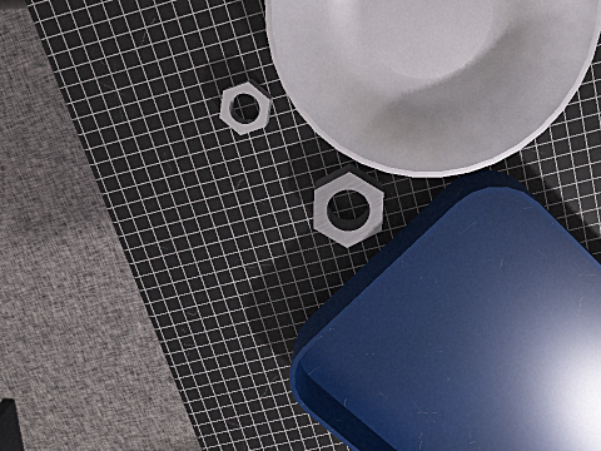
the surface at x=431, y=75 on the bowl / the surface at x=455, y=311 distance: 0.143 metres
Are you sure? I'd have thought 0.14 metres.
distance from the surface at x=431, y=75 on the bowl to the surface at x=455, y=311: 0.143 metres
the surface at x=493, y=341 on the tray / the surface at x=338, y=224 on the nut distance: 0.125 metres
